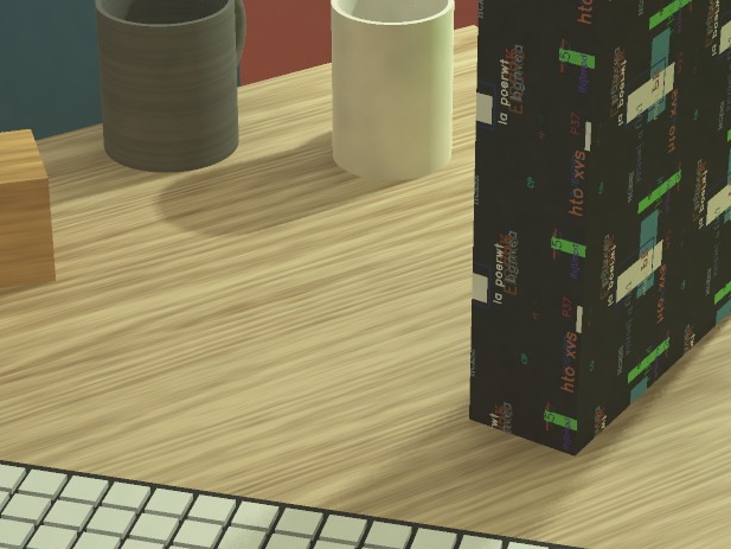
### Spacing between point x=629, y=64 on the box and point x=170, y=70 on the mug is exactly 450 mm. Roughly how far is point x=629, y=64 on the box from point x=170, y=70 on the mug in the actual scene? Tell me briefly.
I get 450 mm.

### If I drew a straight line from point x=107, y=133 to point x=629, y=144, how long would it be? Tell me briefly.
Straight line: 502 mm.

